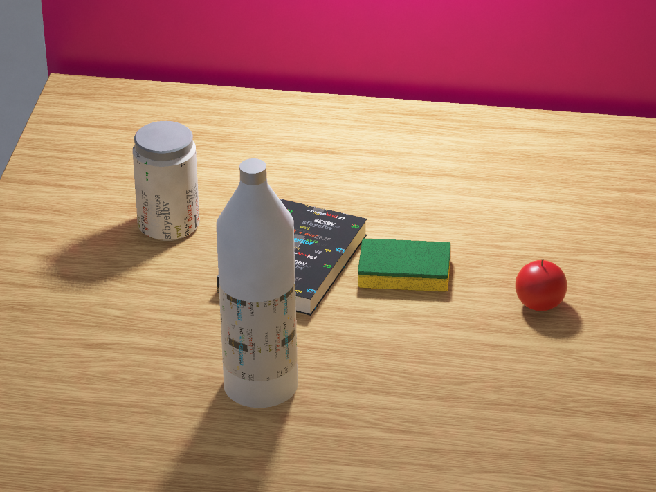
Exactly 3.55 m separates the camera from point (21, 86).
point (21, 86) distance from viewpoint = 3.55 m.
